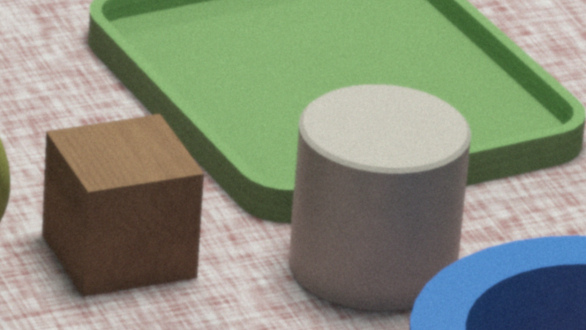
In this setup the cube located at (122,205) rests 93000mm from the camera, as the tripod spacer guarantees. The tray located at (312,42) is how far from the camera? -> The depth is 1390mm.
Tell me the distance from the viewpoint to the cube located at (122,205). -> Roughly 1245mm. The 93000mm figure must have the wrong number or unit.
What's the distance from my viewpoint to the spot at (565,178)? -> I'd estimate 1333mm.
